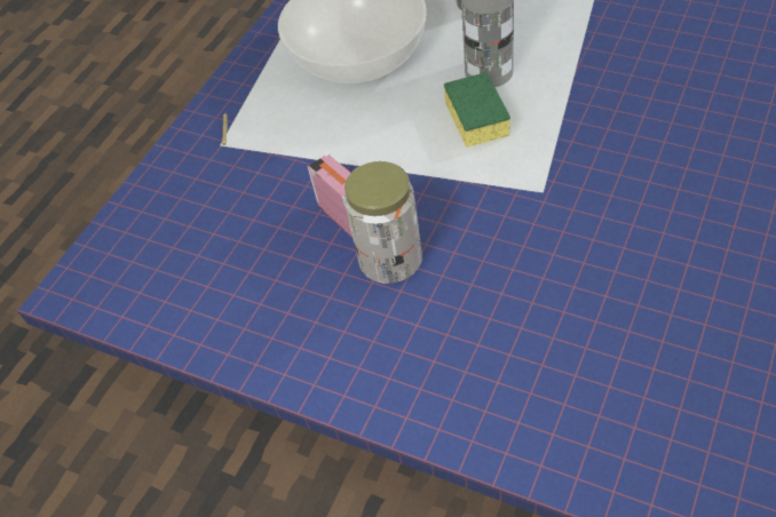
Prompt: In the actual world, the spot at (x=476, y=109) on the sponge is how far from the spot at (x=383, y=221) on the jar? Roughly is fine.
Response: 27 cm

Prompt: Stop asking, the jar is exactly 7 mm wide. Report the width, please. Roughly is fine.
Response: I think there's been a mix-up: it looks like 7 cm, not 7 mm.

